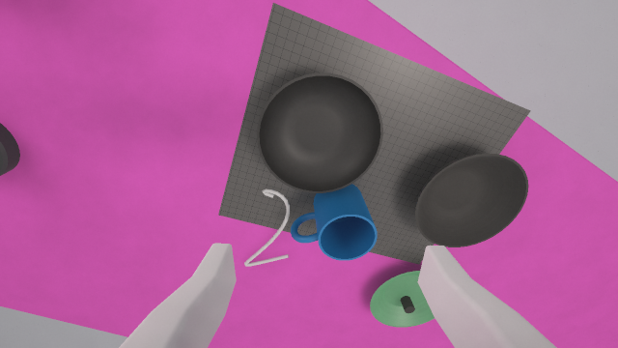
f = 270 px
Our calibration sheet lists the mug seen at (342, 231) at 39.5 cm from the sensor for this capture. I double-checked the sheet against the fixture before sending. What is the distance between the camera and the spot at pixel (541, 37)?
101.8 cm
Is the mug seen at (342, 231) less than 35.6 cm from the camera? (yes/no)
No
